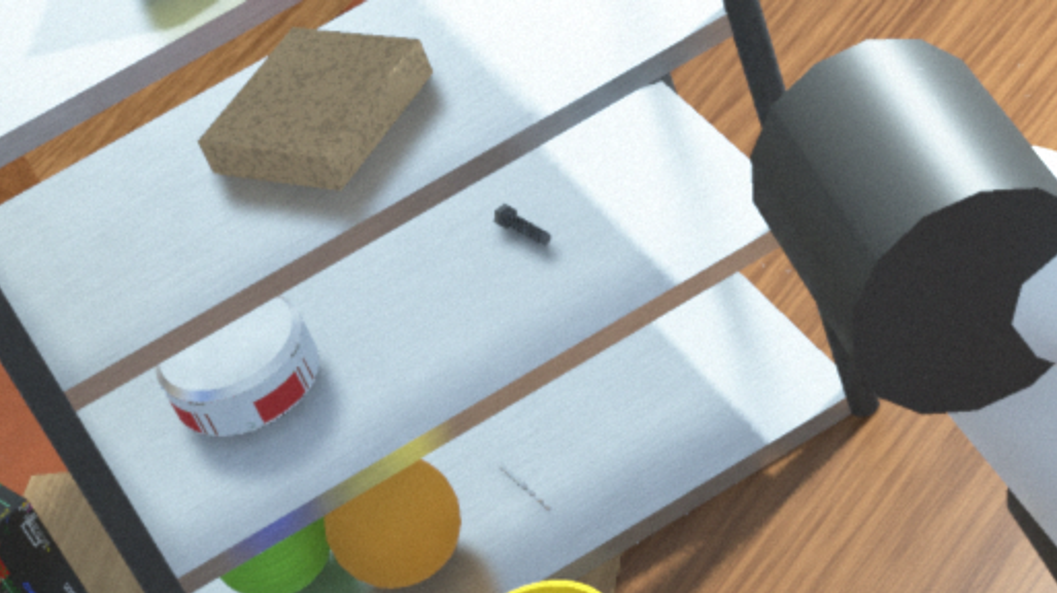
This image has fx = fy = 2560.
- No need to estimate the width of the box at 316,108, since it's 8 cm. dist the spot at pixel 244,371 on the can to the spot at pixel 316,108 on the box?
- about 13 cm
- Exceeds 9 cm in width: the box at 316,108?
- no
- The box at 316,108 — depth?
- about 104 cm
